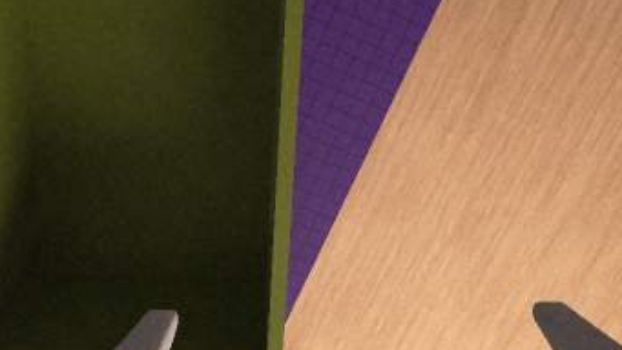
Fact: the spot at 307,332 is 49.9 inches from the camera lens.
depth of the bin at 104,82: 11.7 inches
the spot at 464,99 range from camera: 44 inches
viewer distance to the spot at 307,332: 49.9 inches
